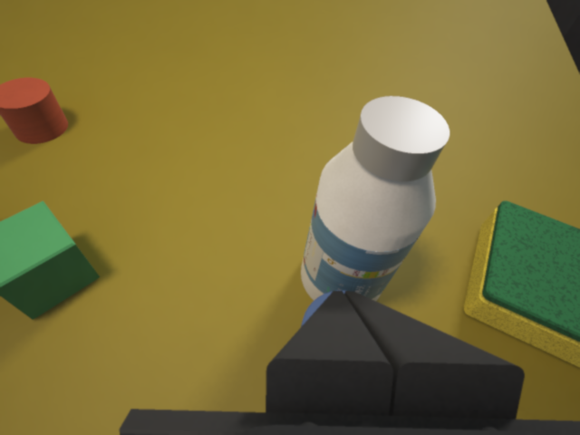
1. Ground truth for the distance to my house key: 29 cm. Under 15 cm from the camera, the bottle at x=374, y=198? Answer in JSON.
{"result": true}
